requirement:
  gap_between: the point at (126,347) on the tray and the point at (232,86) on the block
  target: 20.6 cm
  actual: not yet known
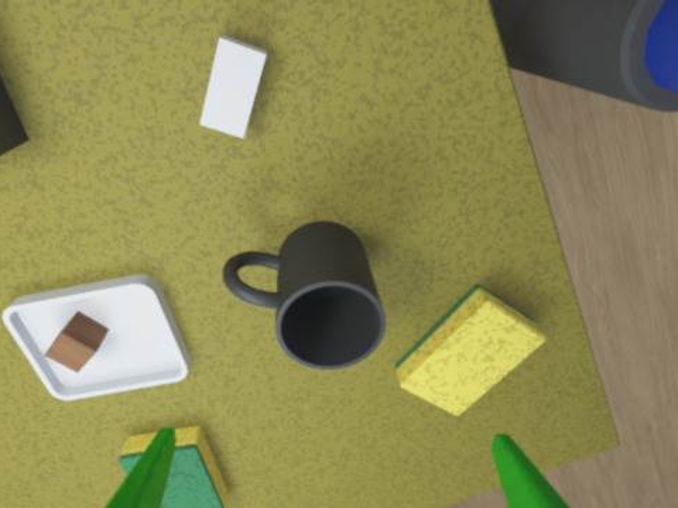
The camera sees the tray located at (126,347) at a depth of 35.9 cm.
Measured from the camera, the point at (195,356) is 37.4 cm away.
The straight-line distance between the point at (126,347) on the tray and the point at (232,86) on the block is 22.9 cm.
